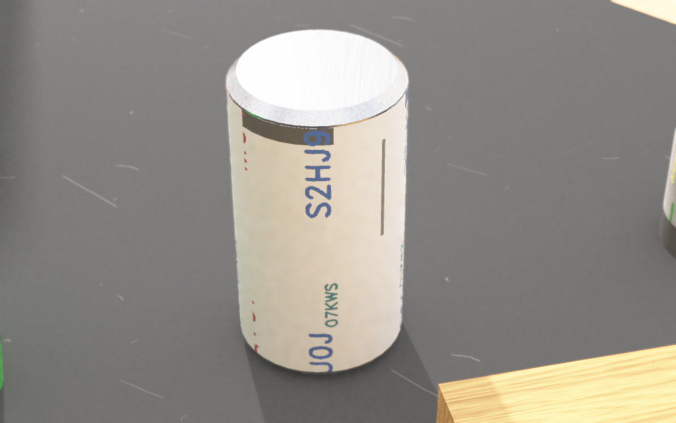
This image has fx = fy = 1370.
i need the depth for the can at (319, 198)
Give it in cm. Around 48.6 cm
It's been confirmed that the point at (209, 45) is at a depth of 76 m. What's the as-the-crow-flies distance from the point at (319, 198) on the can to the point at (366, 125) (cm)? Around 3.2 cm
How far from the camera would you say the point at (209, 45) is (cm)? That 76 m doesn't fit this picture. I'd estimate 76.2 cm.
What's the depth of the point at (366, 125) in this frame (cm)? Around 47.5 cm
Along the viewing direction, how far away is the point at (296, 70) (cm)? Around 49.2 cm
